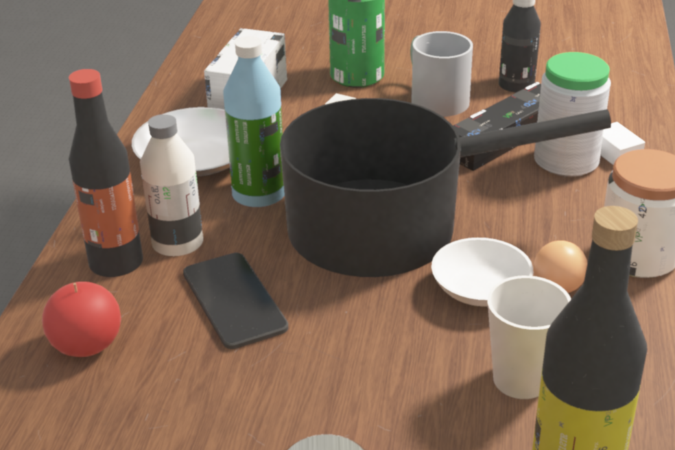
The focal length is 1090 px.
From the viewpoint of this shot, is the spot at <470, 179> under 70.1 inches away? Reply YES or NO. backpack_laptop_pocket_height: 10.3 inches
YES.
